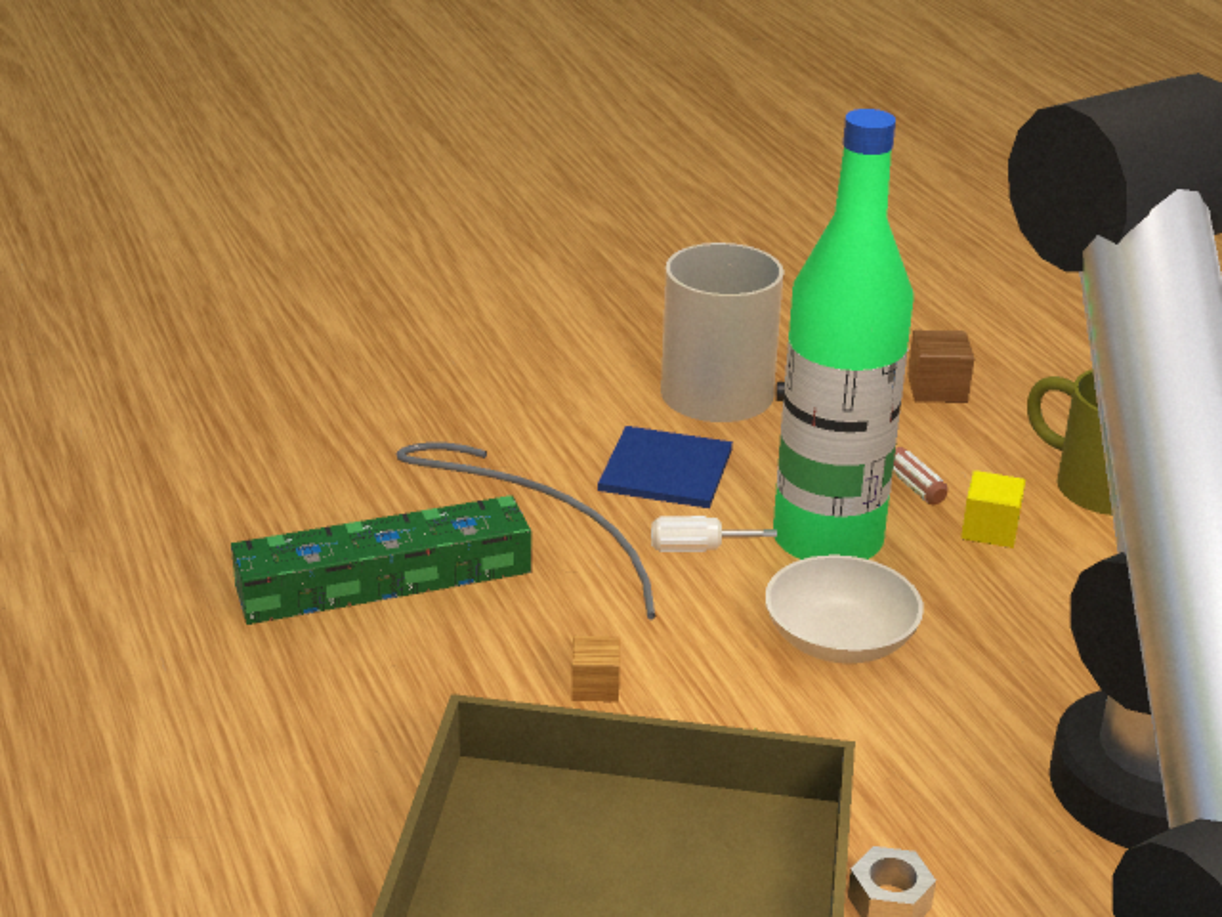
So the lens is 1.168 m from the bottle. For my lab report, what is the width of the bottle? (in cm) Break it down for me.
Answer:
Depth ≈ 116.8 cm (given)
Edge pixels: (788, 329), (908, 341)
Span in pixels = √((908 - 788)² + (341 - 329)²) = 121 px
Focal length ≈ 1860 px
Real span = depth × span in pixels / focal length = 116.8 × 121 / 1860 = 7.6 cm
